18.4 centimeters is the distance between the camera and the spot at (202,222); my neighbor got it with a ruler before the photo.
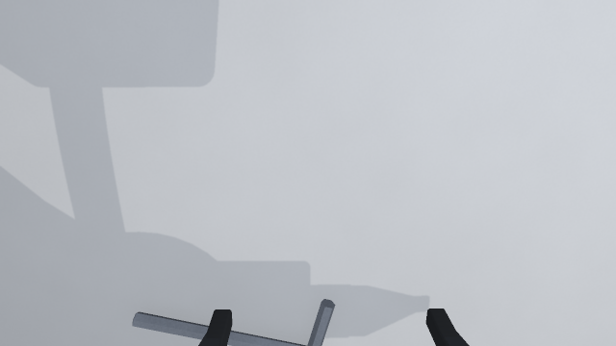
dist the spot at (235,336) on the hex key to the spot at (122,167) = 10.5 centimeters
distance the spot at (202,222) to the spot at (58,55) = 9.6 centimeters
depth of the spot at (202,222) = 18.4 centimeters
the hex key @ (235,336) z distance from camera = 19.9 centimeters
